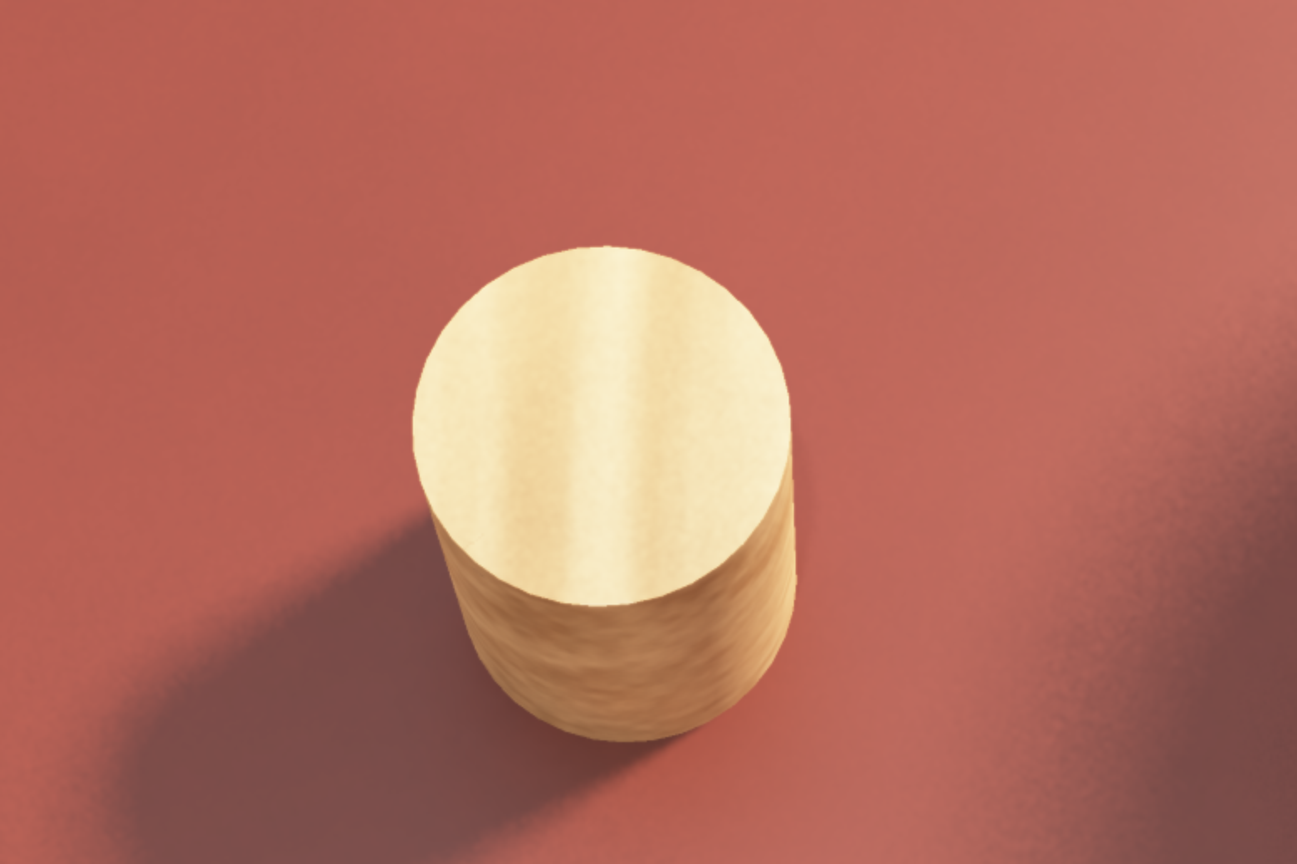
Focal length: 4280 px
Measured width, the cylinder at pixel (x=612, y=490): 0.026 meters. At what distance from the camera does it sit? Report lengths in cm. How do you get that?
Actual size ≈ 2.6 cm (from the question)
Endpoints: (427, 501), (791, 488)
Apparent size = √((791 − 427)² + (501 − 488)²) = 364 px
Distance = focal length × actual size / apparent size = 4280 × 2.6 / 364 = 30.6 cm
